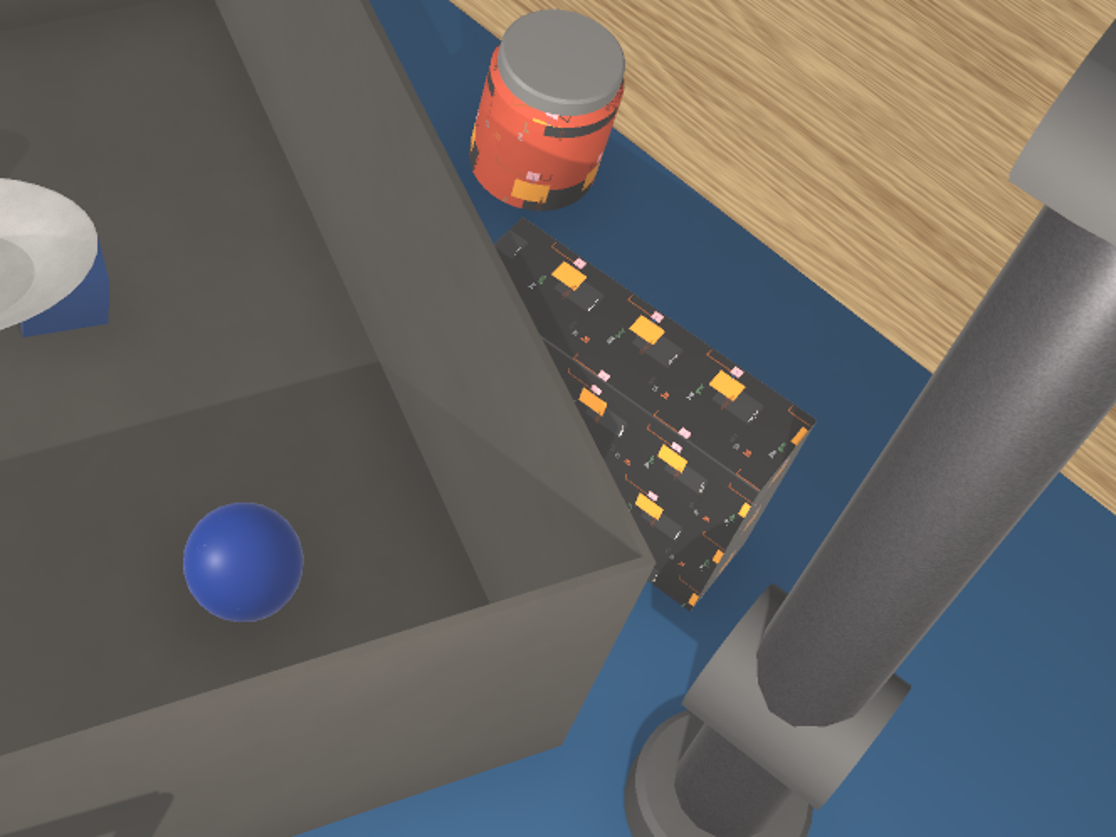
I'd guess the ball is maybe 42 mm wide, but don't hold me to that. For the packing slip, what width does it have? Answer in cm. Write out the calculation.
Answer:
Distance ≈ 105.0 cm
Endpoints: (184, 562), (301, 562)
Apparent size = 301 − 184 = 117 px
Focal length ≈ 1920 px
Actual size = distance × apparent size / focal length = 105.0 × 117 / 1920 = 6.4 cm
